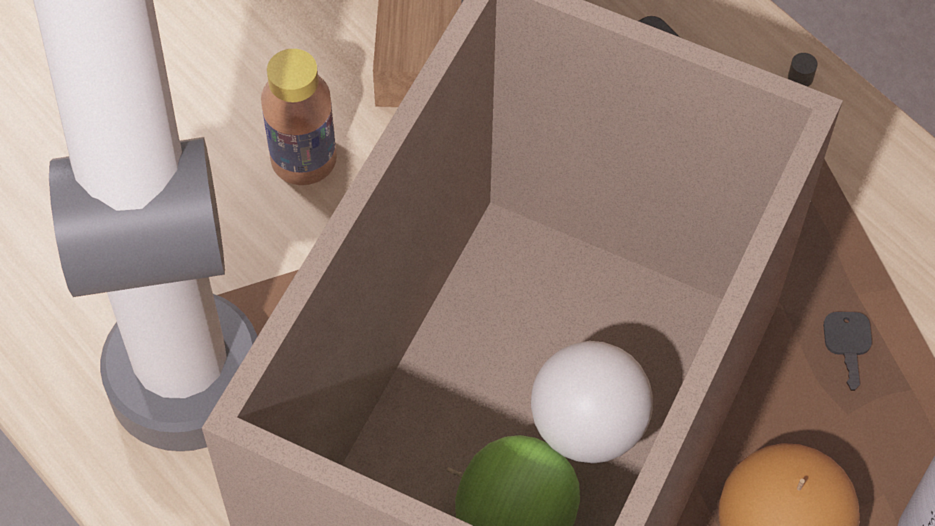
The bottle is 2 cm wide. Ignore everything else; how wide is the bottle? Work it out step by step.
Actual size ≈ 2.0 cm, as given
So the width is 2.0 cm.
